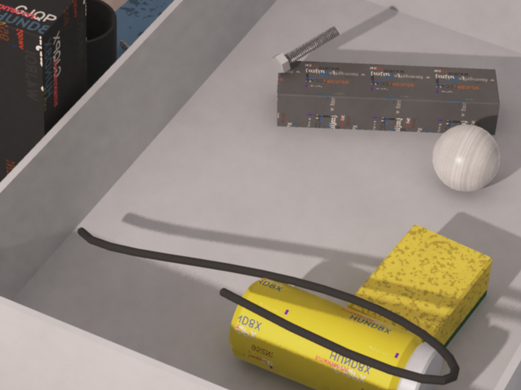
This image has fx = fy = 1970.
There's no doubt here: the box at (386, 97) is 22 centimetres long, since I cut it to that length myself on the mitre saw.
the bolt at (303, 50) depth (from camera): 195 centimetres
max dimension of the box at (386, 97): 22 centimetres
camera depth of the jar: 164 centimetres
